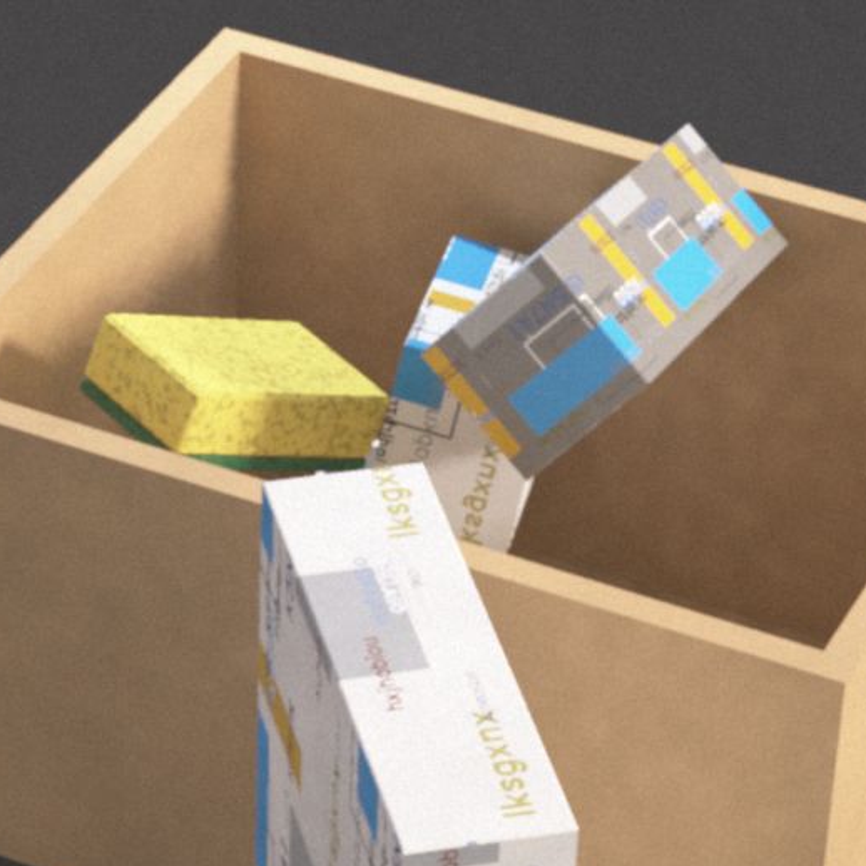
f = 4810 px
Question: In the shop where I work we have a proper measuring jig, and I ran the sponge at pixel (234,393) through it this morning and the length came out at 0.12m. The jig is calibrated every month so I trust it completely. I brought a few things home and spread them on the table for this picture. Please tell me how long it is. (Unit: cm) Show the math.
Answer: Real span = 12.0 cm (as stated)
So the length is 12.0 cm.
